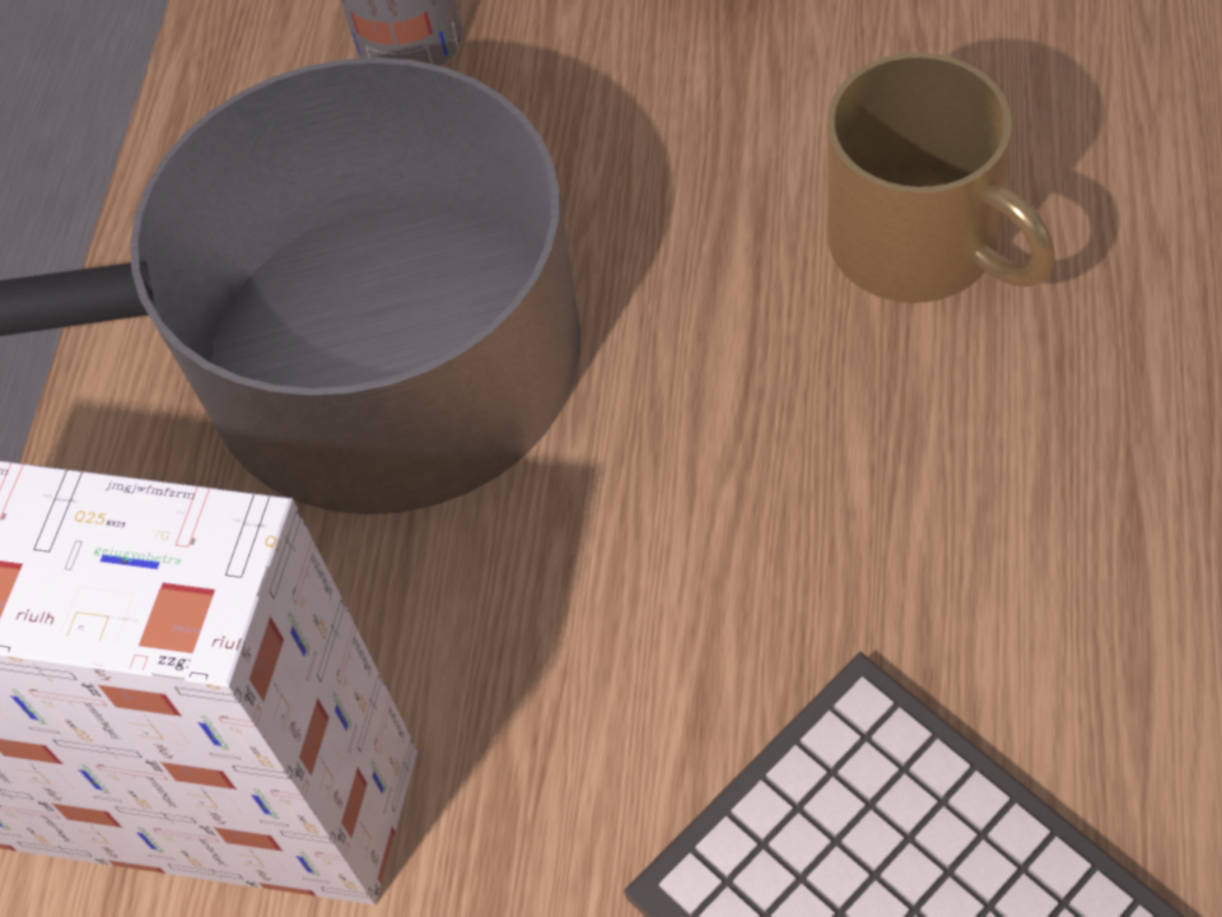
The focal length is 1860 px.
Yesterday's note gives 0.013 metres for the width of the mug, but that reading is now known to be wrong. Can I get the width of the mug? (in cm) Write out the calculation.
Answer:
Distance from the camera ~ 78.2 cm
Endpoints: (828, 191), (1005, 163)
Apparent size = sqrt((1005 - 828)**2 + (191 - 163)**2) = 179 px
True size = distance from the camera * apparent size / focal length = 78.2 * 179 / 1860 = 7.5 cm
